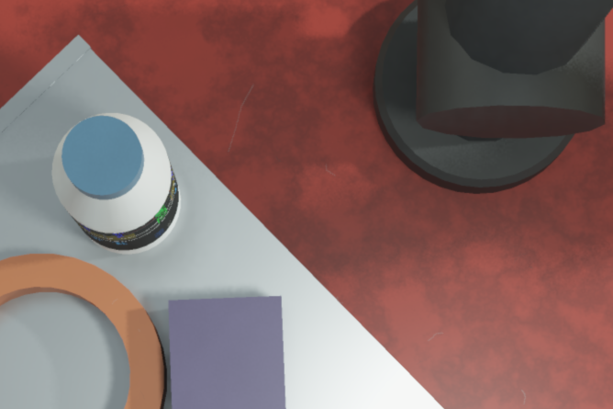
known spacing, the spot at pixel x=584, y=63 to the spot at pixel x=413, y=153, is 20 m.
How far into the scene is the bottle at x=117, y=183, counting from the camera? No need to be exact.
Depth: 74 cm.
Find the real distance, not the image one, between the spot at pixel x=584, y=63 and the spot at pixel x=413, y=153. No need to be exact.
I think there's been a mix-up: it looks like 20 cm, not 20 m.
